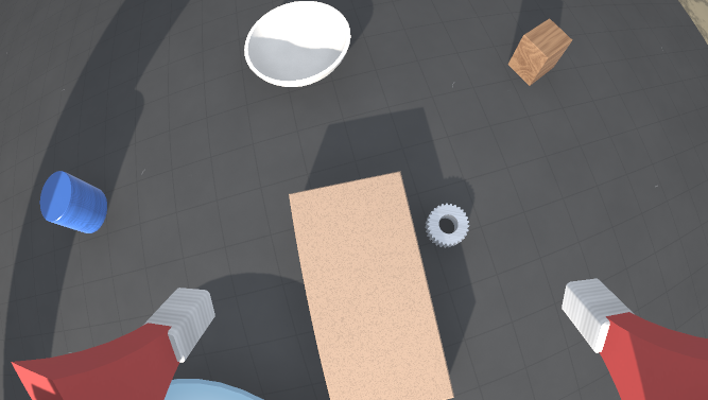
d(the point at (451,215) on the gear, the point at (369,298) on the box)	0.08 m
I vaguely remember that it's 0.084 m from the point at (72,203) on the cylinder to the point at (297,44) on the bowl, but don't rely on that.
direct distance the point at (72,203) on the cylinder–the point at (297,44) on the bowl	0.224 m
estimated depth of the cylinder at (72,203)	0.231 m
